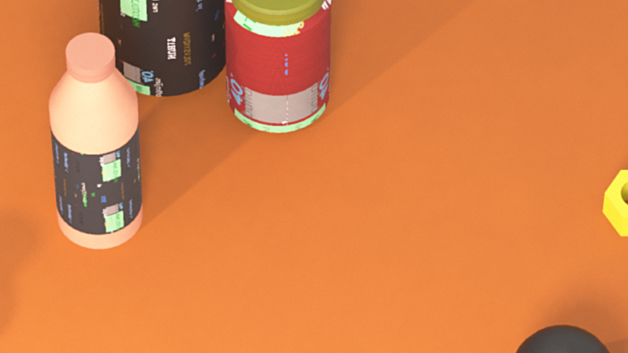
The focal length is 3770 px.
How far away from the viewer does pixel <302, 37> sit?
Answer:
242 cm
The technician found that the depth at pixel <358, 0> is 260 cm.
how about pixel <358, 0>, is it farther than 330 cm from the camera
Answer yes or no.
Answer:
no
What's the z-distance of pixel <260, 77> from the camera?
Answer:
248 cm
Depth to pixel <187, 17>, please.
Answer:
248 cm
